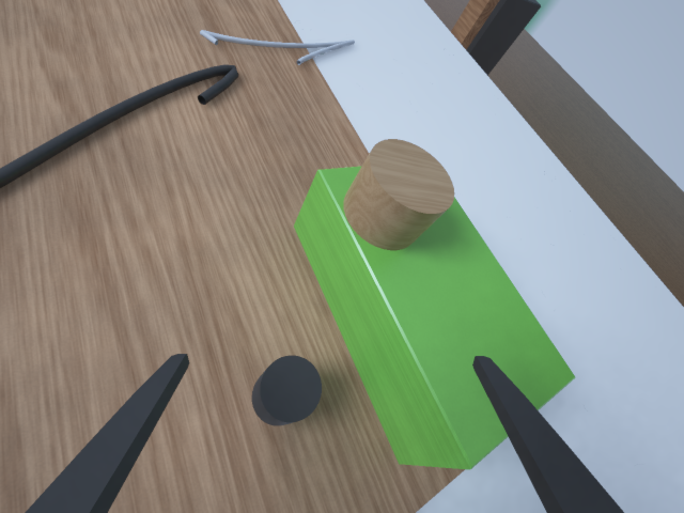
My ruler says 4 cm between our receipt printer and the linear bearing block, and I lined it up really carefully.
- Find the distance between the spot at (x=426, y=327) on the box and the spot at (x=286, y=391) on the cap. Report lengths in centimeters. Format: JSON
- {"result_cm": 6}
